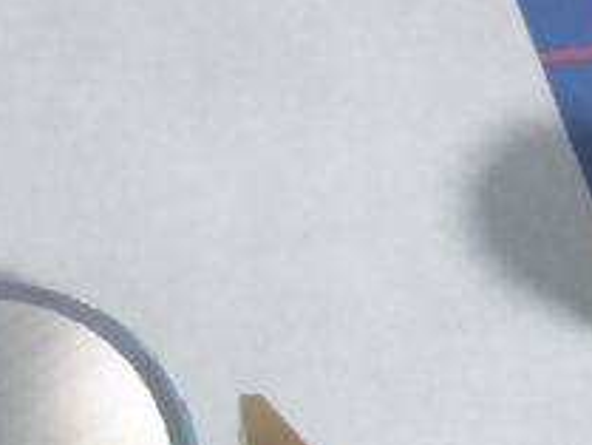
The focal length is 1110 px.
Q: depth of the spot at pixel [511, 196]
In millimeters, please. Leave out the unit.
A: 268
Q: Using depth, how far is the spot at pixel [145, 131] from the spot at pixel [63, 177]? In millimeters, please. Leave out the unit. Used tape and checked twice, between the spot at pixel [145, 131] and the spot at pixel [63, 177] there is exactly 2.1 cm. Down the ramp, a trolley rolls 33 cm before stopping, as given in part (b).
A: 21
